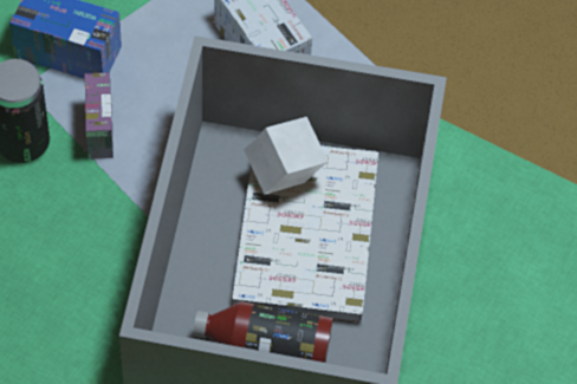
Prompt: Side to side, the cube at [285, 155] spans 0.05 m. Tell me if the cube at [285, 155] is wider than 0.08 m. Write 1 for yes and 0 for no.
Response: 0

